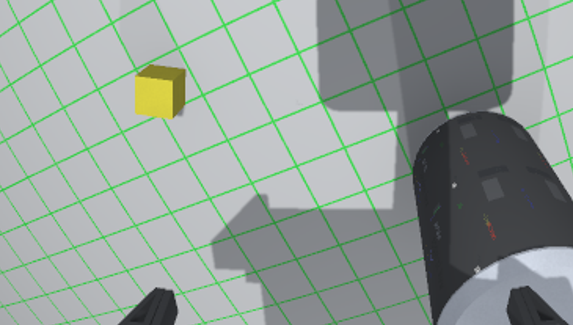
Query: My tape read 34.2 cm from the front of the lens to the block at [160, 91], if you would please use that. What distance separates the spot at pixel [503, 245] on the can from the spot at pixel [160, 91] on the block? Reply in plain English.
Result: I get 23.2 cm.
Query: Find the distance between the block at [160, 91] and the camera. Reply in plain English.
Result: 34.2 cm, as you mentioned.
